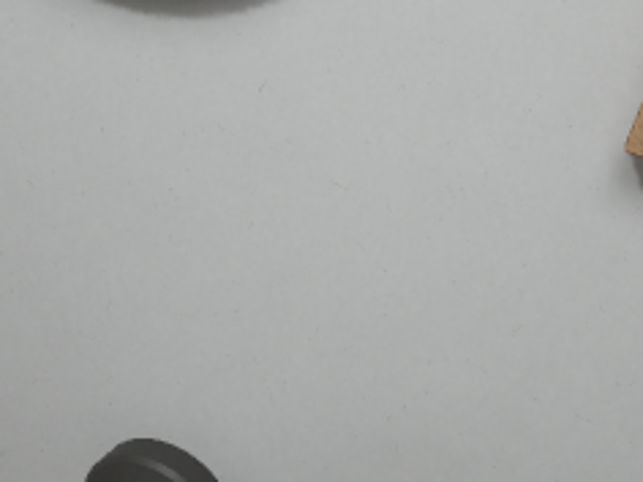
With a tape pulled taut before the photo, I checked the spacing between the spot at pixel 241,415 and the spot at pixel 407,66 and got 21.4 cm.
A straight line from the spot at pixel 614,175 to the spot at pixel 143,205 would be 23.1 cm long.
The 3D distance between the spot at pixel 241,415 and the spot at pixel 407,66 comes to 21.4 cm.
